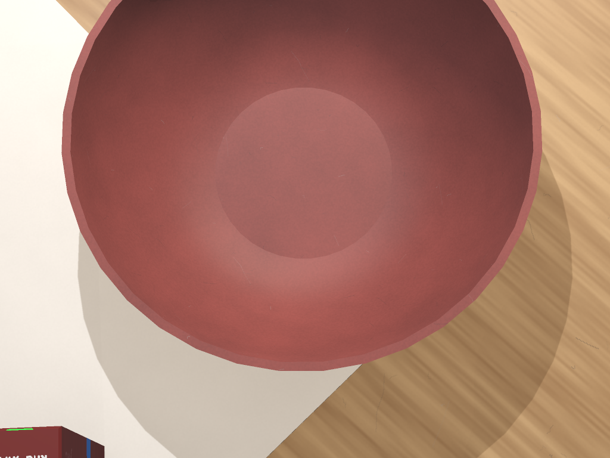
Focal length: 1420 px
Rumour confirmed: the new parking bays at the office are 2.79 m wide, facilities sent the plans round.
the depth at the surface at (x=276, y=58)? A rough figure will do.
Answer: 0.54 m
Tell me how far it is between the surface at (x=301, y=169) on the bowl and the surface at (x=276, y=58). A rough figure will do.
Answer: 0.04 m
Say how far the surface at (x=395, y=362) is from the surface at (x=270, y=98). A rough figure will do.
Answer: 0.11 m
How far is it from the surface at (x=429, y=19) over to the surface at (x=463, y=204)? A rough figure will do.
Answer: 0.07 m
